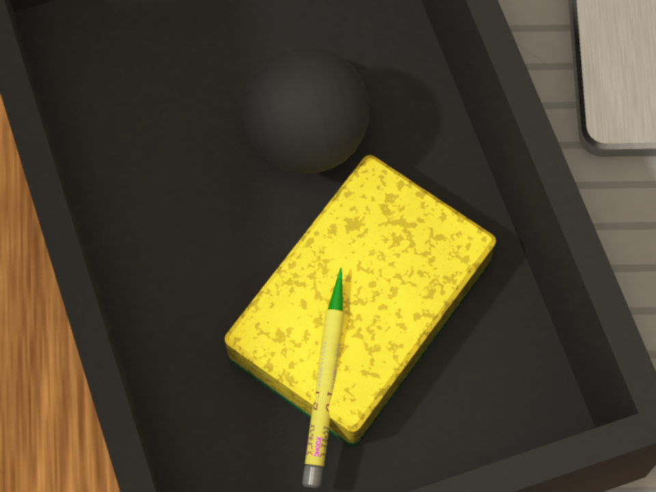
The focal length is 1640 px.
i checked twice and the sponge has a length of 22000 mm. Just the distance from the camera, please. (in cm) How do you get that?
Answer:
22000 mm can't be right, so I'll go by the picture.
True size: about 10.4 cm
Opposite edges: (284, 400), (433, 196)
Size in the image = sqrt((433 - 284)^2 + (400 - 196)^2) = 253 px
Distance from the camera = focal length * true size / size in the image = 1640 * 10.4 / 253 = 67.4 cm
